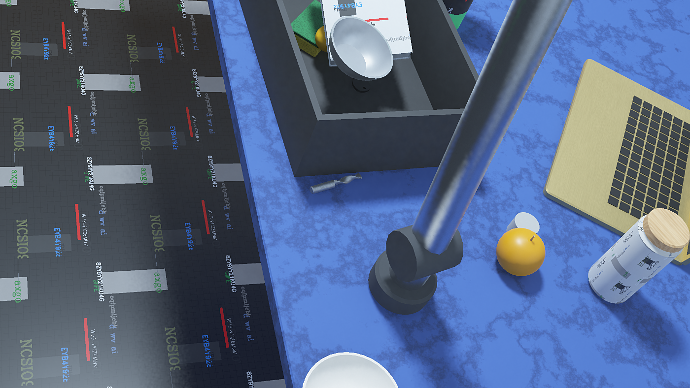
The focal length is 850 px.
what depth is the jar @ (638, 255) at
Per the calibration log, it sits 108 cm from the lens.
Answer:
108 cm
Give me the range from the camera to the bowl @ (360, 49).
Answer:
118.9 cm
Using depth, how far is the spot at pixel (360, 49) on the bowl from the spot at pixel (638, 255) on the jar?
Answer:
46.6 cm
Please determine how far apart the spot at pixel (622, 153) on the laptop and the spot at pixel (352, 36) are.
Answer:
47.8 cm
